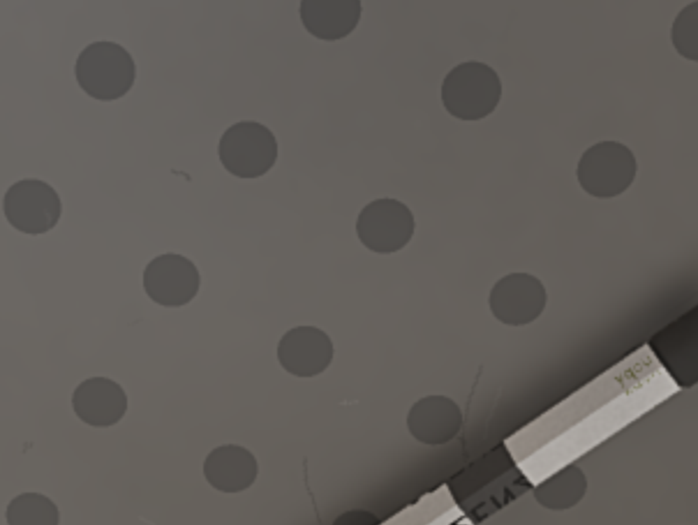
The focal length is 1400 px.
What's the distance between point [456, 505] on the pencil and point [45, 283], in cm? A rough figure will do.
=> about 7cm
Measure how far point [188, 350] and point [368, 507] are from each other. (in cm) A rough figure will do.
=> about 4cm
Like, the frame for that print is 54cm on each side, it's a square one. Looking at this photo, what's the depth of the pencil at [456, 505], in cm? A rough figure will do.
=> about 22cm
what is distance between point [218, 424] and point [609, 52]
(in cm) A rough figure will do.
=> about 8cm
